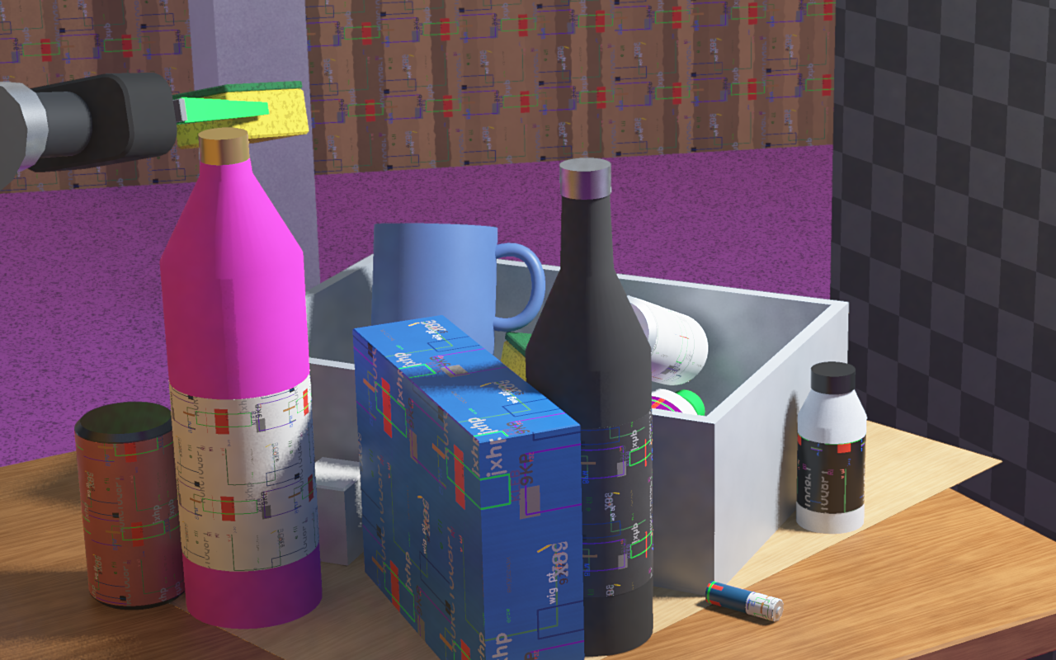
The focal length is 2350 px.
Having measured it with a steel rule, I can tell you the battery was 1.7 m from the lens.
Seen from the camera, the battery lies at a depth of 1.7 m.
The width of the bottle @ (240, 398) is 0.1 m.
